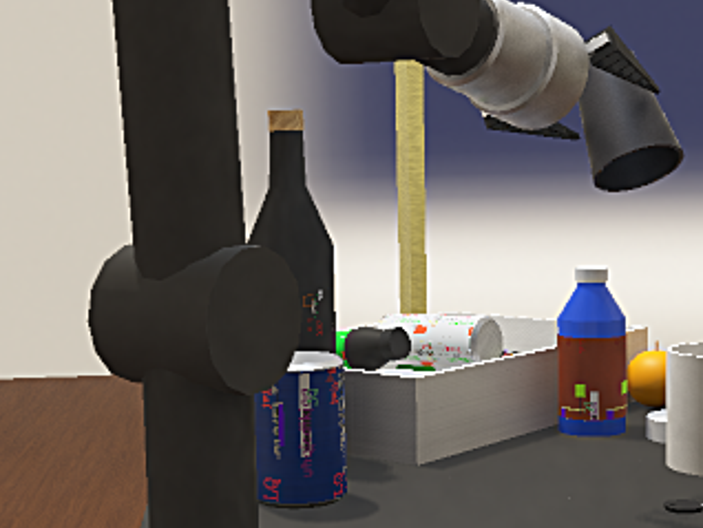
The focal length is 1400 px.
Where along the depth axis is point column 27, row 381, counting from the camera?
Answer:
561.6 cm
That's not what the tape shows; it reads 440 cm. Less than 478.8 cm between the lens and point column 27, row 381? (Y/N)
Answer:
Y
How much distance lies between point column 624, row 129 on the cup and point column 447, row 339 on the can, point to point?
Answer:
30.1 cm
